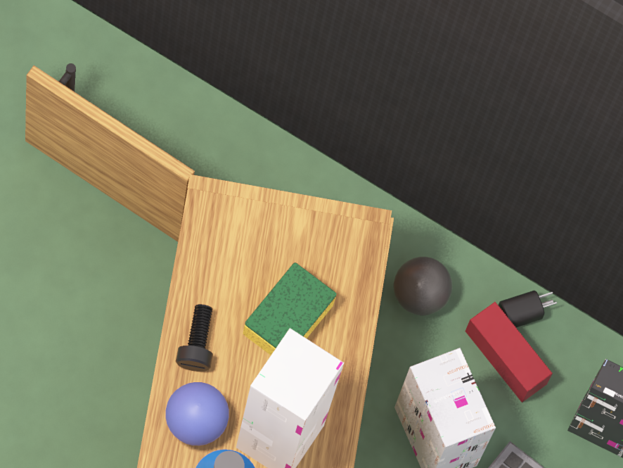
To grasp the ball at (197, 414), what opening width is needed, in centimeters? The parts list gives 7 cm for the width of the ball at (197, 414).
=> 7 cm, as you mentioned.
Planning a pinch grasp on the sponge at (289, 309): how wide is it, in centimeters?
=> 7 cm
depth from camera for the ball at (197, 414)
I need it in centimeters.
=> 378 cm.
